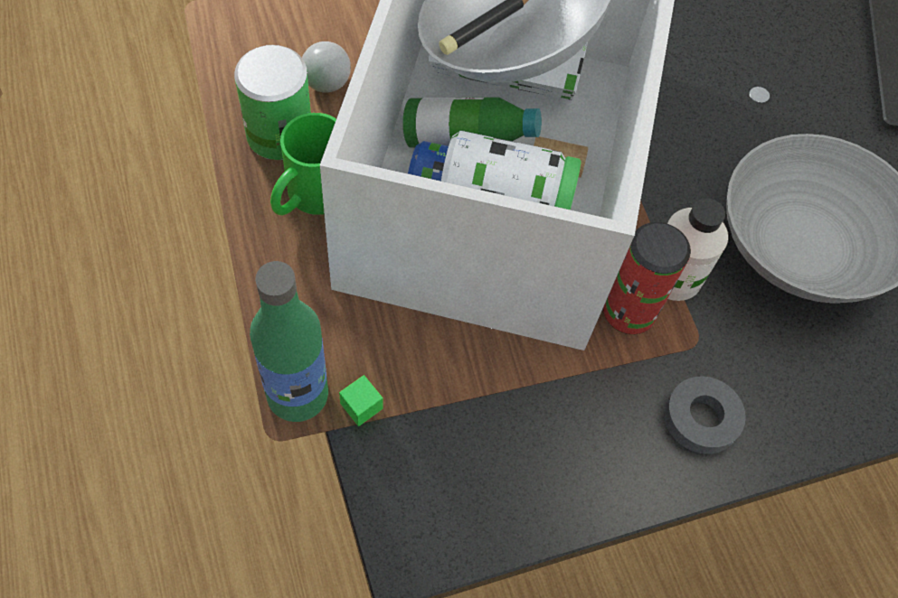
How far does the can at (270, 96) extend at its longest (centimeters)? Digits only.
12.2
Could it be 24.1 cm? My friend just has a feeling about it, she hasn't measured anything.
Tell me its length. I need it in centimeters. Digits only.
12.2
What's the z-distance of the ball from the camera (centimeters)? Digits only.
109
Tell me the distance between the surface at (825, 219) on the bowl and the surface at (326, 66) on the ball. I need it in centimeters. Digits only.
55.7
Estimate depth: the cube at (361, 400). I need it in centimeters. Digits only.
92.1
